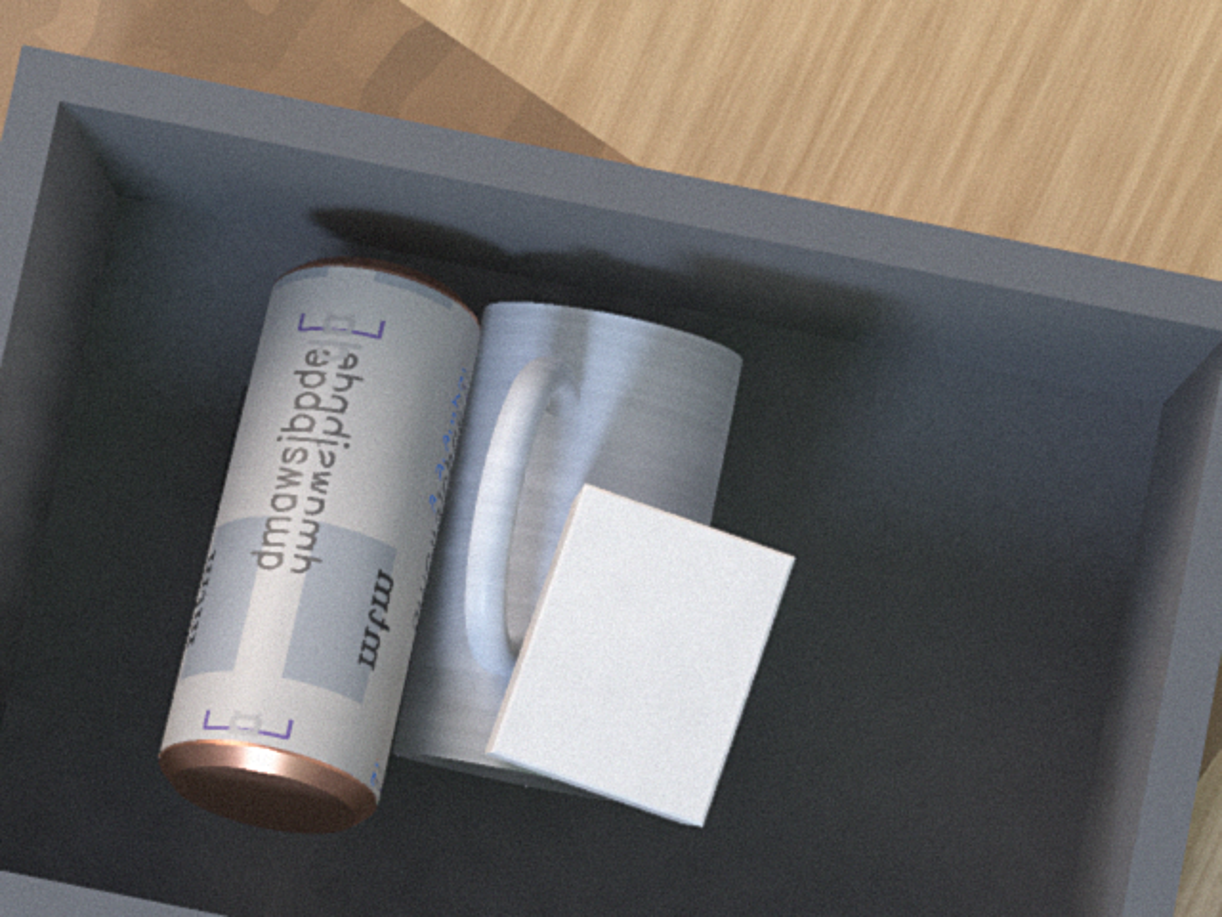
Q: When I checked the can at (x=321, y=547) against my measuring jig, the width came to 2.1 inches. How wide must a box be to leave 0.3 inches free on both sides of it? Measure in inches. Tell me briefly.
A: Going by the figure you gave, it's 2.7 inches.
